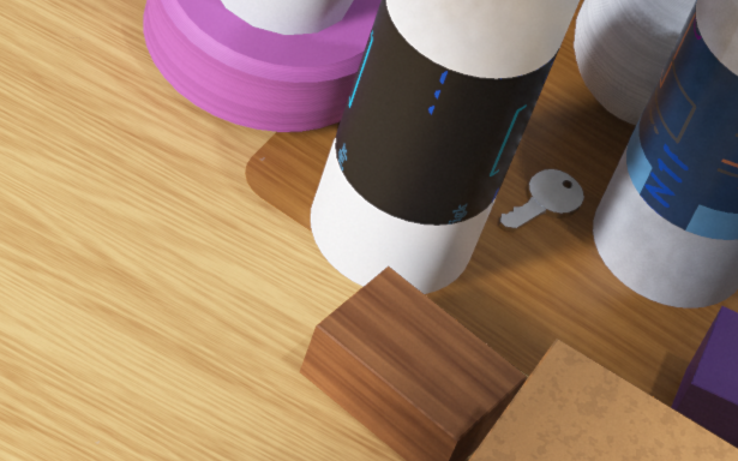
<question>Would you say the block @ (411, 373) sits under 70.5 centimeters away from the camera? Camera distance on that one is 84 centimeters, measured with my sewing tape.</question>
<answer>no</answer>
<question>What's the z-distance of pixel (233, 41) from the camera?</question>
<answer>about 90.7 centimeters</answer>
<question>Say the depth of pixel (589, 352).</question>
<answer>about 90 centimeters</answer>
